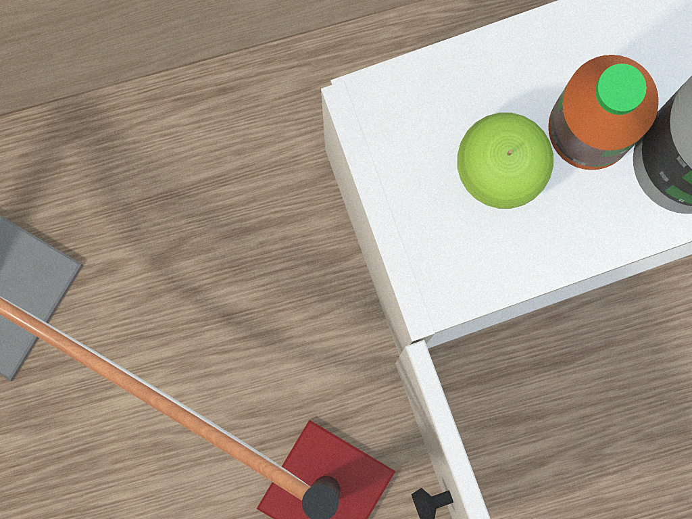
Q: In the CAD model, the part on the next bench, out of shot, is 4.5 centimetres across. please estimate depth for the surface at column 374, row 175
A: 129.5 centimetres
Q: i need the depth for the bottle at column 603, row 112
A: 117.2 centimetres
